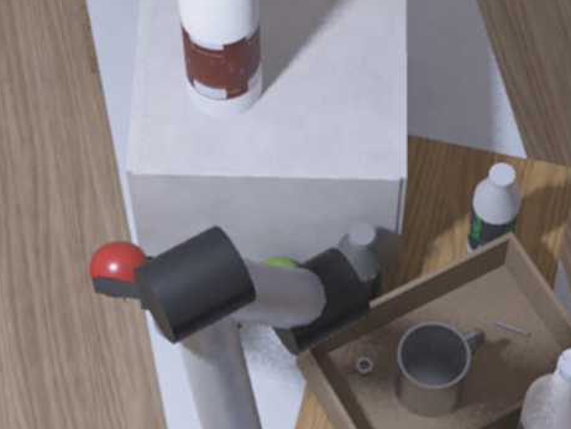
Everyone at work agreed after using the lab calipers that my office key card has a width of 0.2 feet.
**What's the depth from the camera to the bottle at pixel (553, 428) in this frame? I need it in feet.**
6.5 feet

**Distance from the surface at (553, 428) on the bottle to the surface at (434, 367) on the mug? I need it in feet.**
0.9 feet

